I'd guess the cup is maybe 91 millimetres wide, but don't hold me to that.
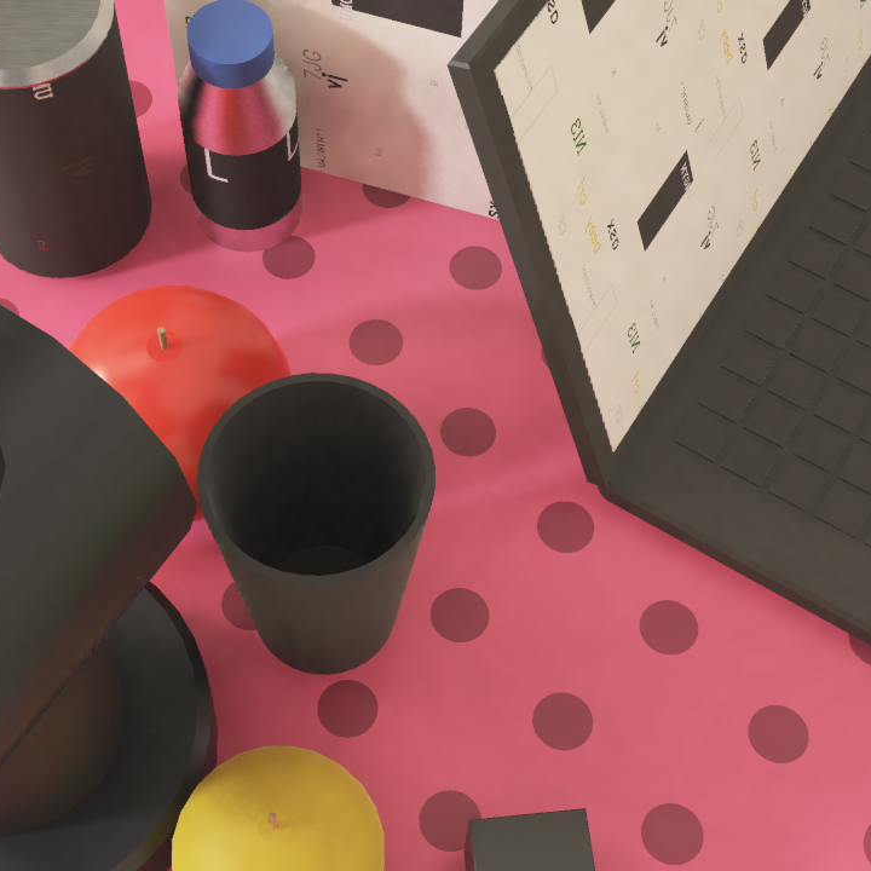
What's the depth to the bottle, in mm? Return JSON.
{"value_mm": 619}
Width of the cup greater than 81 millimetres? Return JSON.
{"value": false}
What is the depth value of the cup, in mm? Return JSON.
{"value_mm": 601}
